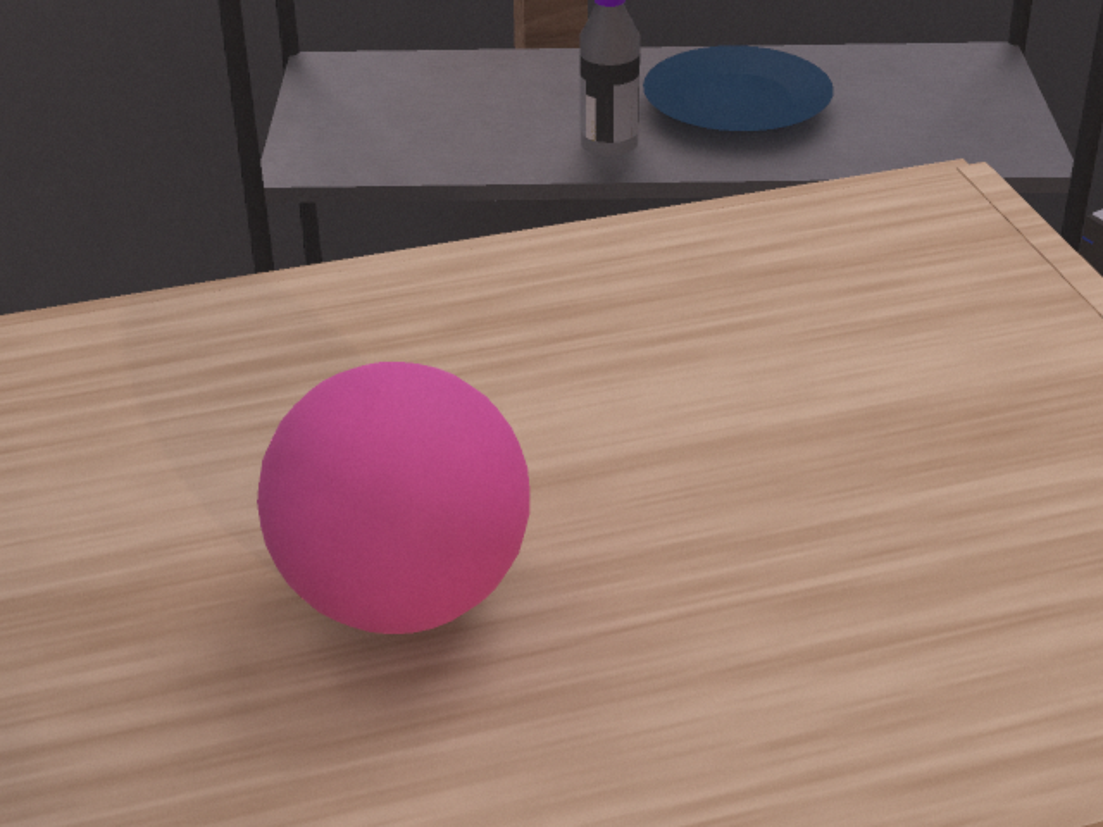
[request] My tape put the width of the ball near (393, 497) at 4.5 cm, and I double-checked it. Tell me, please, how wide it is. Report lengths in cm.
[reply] 4.5 cm
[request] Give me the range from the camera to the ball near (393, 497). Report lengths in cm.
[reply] 28.5 cm
